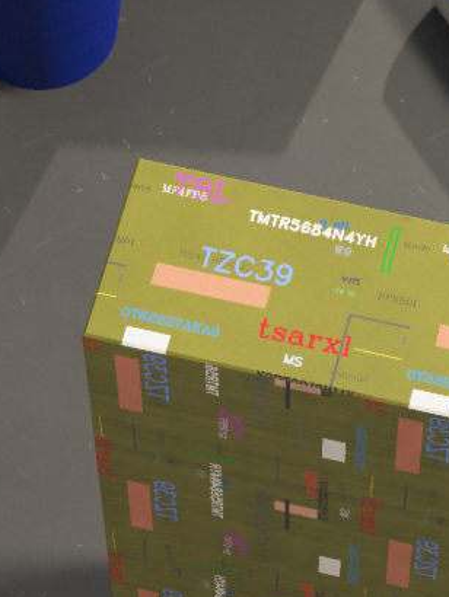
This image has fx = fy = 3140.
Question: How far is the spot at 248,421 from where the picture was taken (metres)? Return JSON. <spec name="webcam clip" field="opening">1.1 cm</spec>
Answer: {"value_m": 0.888}

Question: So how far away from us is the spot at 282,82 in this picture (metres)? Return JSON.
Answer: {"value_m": 1.238}

